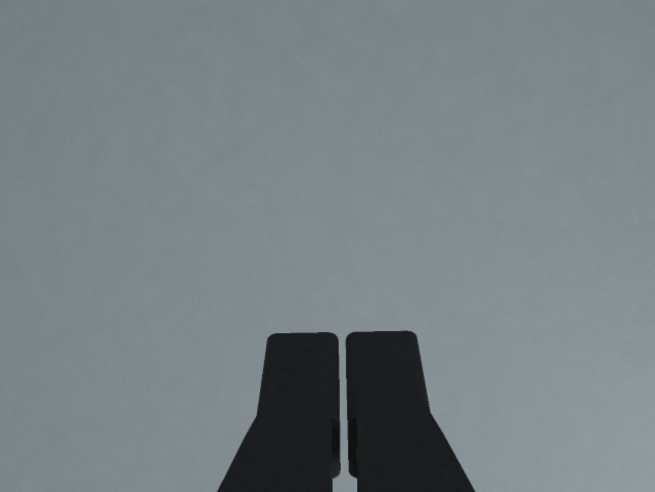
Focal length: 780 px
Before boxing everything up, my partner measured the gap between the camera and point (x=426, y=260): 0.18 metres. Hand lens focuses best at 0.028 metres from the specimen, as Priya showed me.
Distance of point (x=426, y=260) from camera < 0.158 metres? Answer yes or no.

No

